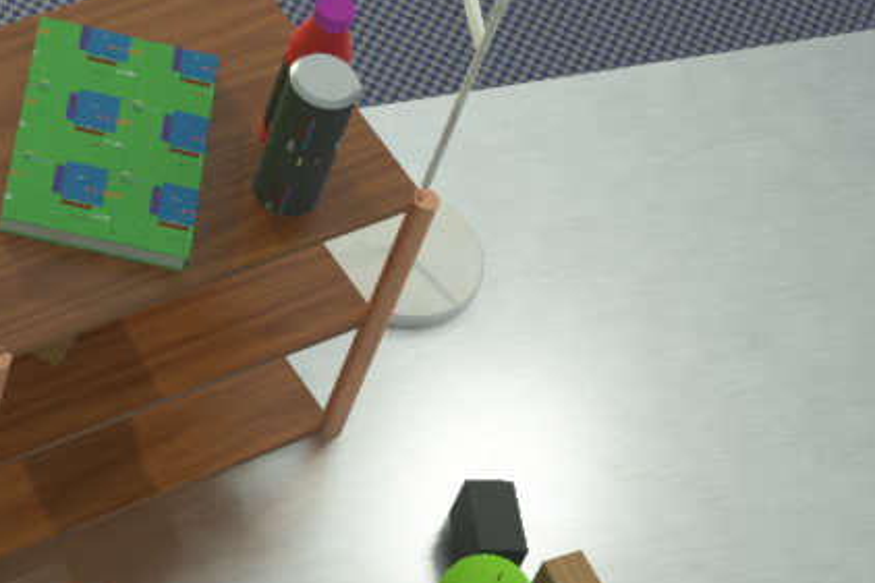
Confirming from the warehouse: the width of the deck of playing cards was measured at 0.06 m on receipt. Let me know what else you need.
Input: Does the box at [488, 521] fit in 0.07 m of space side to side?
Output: Yes.
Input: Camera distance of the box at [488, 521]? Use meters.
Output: 2.47
